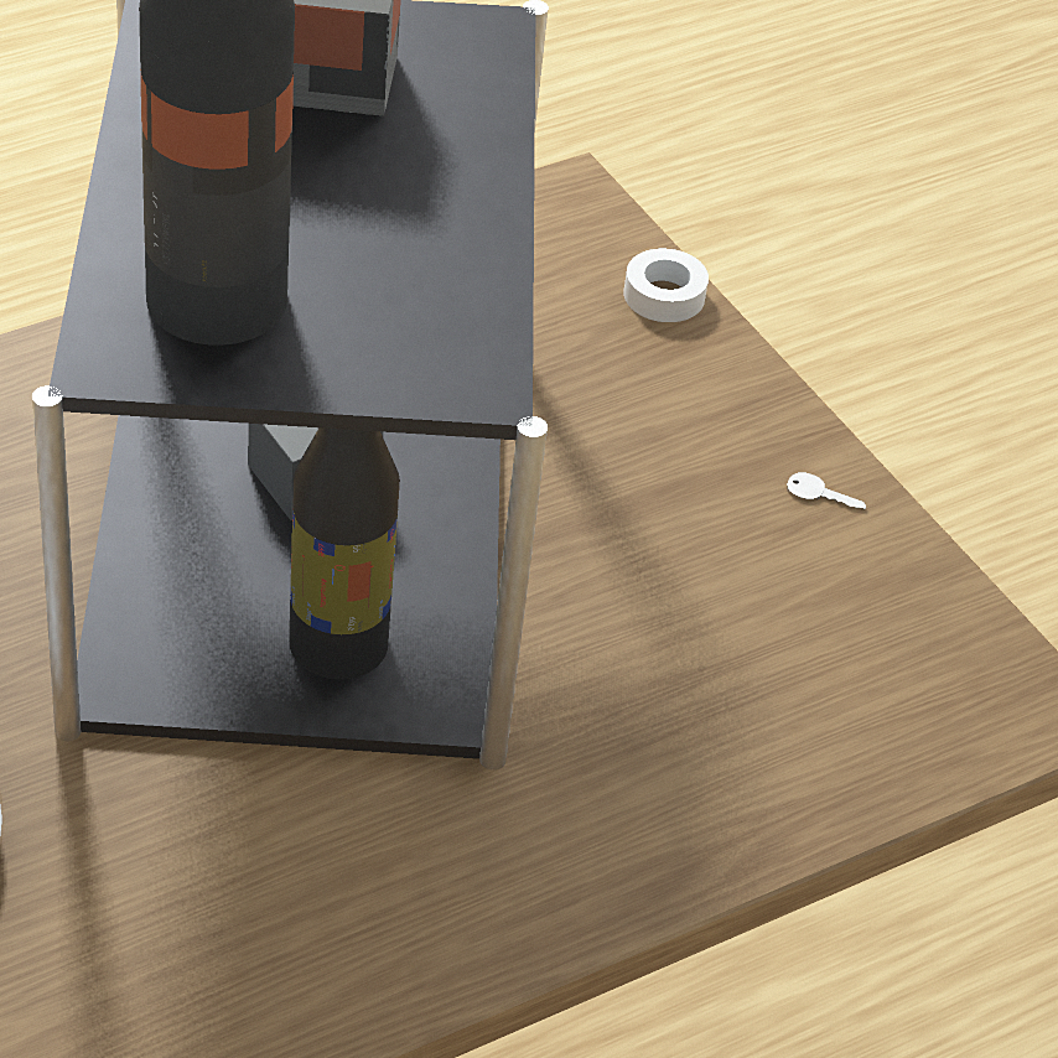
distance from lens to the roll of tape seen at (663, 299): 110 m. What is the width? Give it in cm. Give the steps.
110 m can't be right, so I'll go by the picture.
Distance from the camera ≈ 181.4 cm
Endpoints: (626, 278), (704, 291)
Size in pixels = √((704 − 626)² + (291 − 278)²) = 79 px
Focal length ≈ 2640 px
True size = distance from the camera × size in pixels / focal length = 181.4 × 79 / 2640 = 5.4 cm
